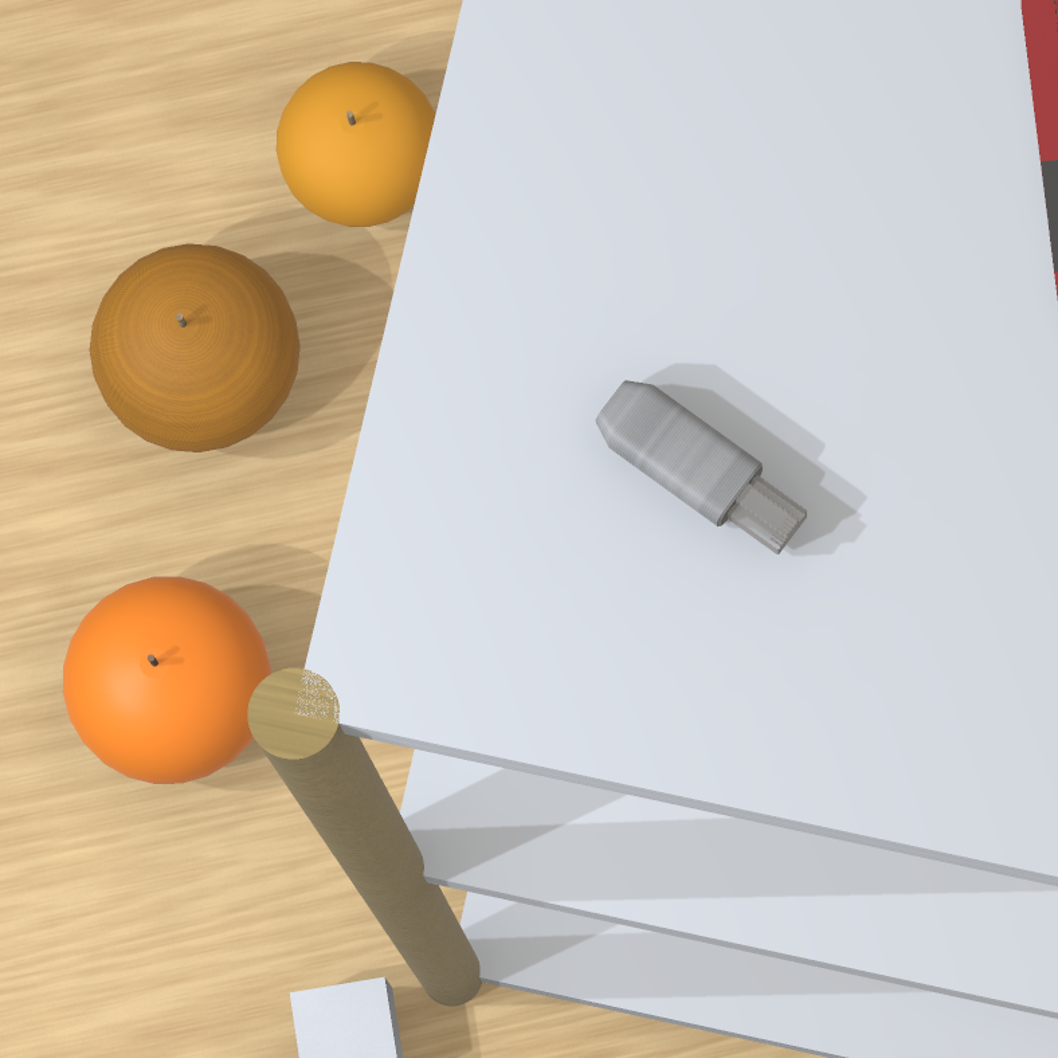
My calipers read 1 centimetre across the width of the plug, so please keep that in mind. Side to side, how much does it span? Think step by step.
Physical size = 1.0 cm (from the question)
Answer: 1.0 cm
